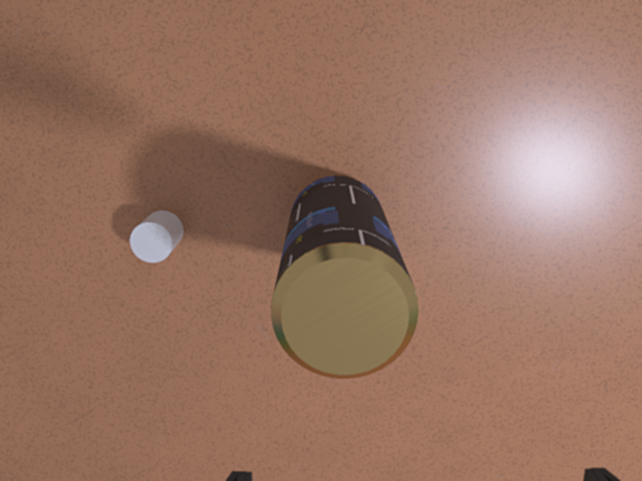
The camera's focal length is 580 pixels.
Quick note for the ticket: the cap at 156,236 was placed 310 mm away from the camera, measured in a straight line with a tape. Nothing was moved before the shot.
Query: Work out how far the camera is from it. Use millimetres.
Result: 310 mm.
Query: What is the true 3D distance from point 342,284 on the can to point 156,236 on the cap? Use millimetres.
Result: Approximately 146 mm.
